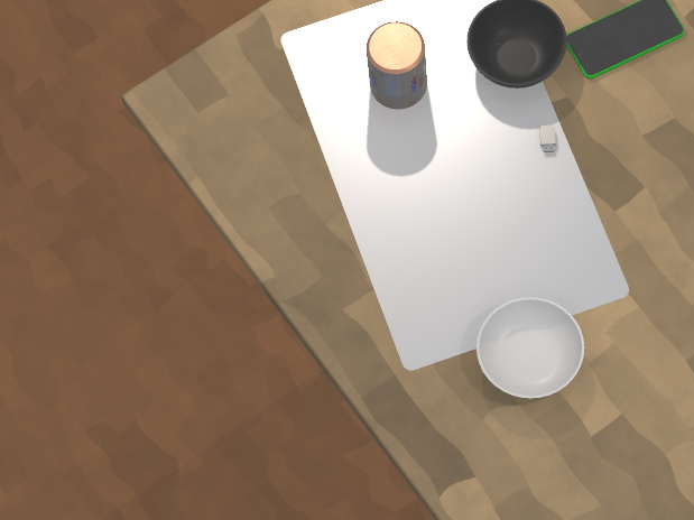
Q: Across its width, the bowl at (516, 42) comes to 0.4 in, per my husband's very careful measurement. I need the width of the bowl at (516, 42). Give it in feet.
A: I think there's been a mix-up: it looks like 0.4 feet, not 0.4 in.
